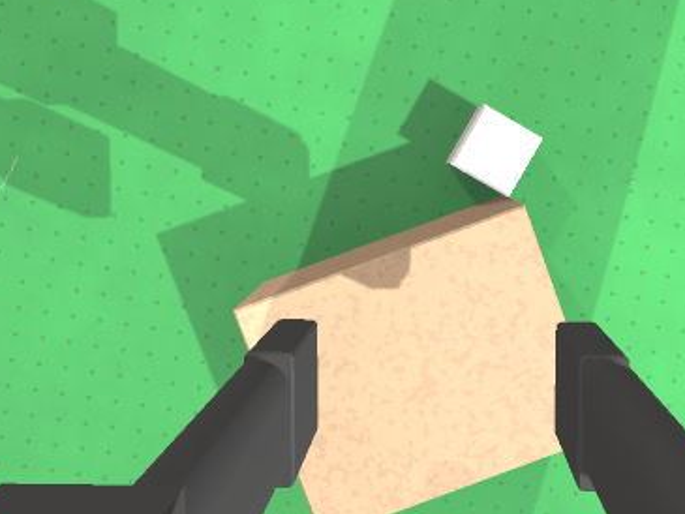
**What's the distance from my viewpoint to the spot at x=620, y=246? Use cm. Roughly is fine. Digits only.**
23

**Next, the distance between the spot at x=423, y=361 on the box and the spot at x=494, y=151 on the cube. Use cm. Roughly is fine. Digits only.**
7

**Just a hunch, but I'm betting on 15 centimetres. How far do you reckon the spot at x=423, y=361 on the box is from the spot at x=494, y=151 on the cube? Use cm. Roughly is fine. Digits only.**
7

